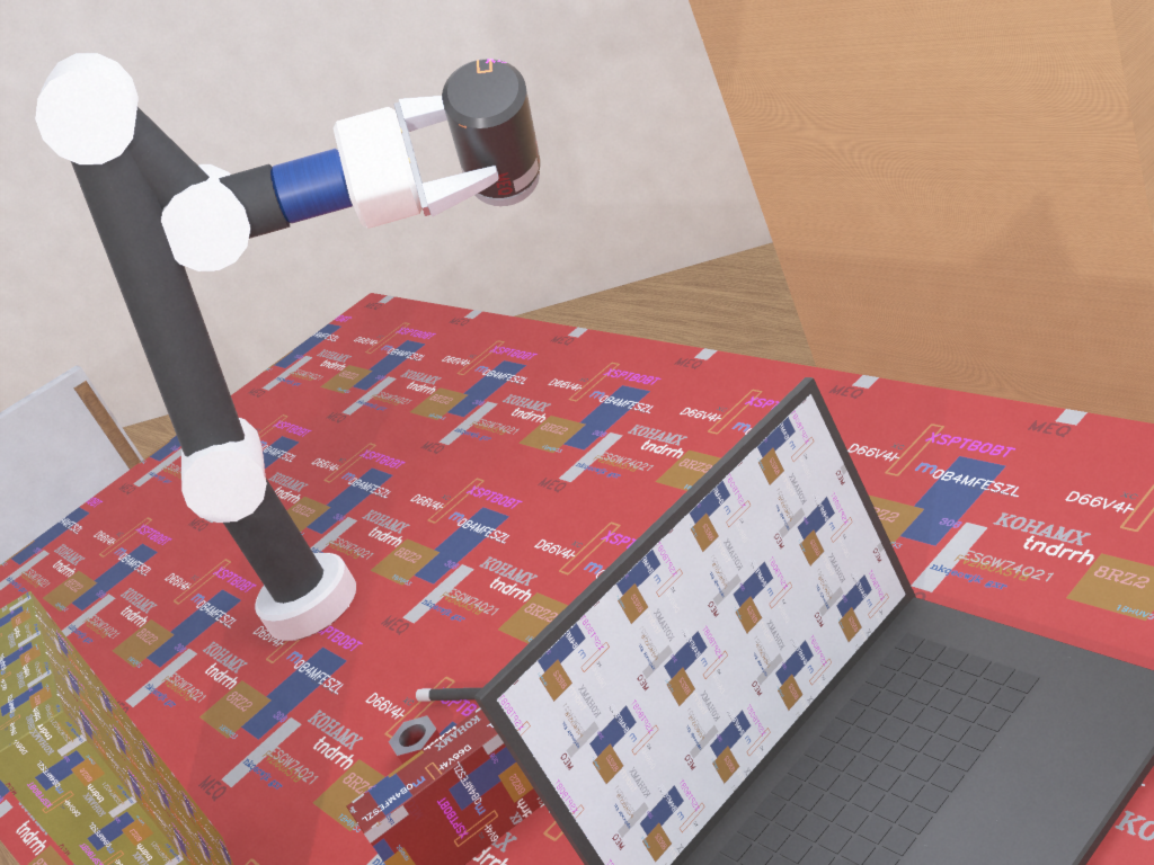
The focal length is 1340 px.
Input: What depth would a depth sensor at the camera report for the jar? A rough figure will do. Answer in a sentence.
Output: It's roughly 115 centimeters from the lens.
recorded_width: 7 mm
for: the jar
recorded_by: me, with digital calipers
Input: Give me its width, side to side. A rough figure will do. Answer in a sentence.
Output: 7 mm can't be right. It looks like about 7 centimeters.
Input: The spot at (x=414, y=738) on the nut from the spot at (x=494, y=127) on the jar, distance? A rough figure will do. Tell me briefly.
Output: Roughly 52 centimeters in a straight line.
